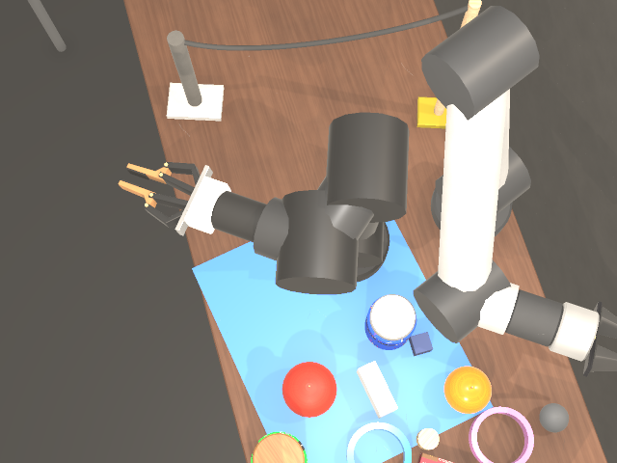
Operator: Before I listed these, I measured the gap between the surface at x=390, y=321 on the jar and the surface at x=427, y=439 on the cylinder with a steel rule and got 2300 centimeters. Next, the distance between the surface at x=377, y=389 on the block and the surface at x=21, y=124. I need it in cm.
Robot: Roughly 159.3 centimeters in a straight line.
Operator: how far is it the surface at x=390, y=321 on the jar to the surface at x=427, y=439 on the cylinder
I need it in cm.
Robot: 2300 centimeters can't be right. It looks like about 18.6 centimeters.
